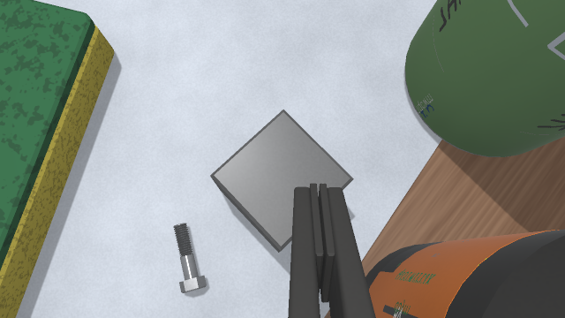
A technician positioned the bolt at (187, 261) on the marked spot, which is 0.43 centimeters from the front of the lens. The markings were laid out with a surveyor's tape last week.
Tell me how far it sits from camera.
Roughly 14.8 centimeters. The 0.43 centimeters figure must have the wrong number or unit.
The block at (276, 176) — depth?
Approximately 13 centimeters
